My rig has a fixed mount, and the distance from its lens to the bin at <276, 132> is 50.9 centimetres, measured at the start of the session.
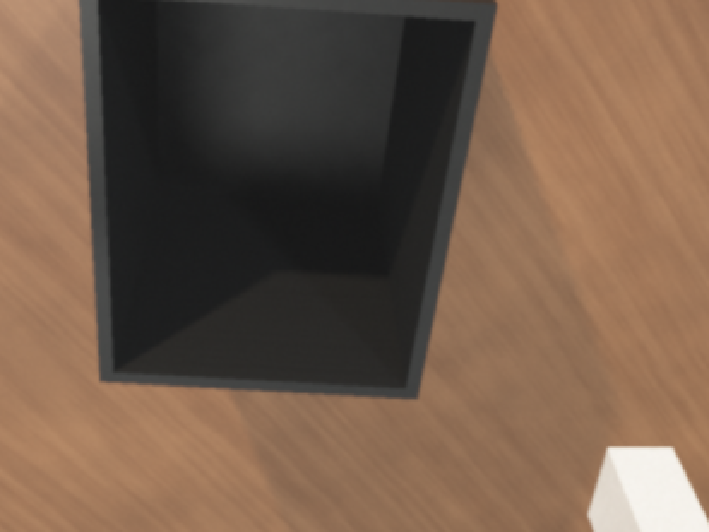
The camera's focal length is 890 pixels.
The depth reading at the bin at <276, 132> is 50.9 centimetres.
